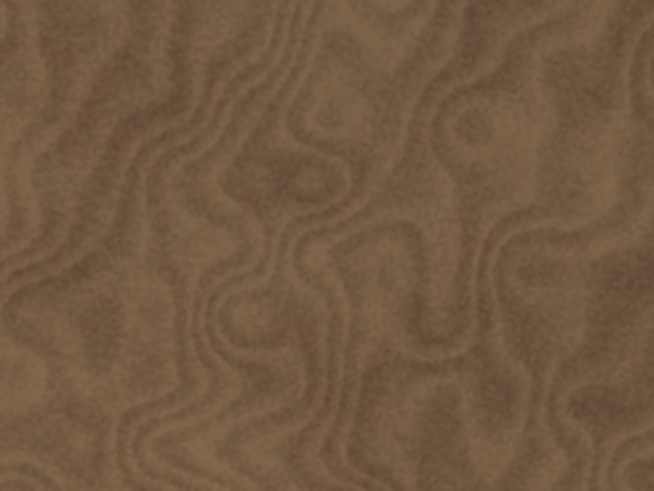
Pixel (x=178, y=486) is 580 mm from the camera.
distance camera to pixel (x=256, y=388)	577 mm
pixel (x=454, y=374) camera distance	579 mm
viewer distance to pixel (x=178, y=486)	580 mm
